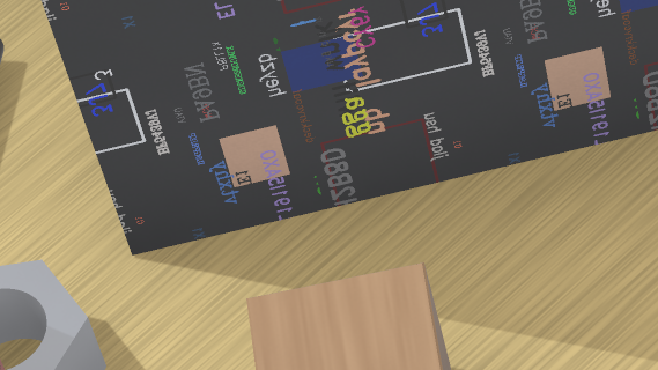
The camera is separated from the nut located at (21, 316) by 86.3 cm.
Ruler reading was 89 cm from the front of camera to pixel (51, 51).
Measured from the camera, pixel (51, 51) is 89 cm away.
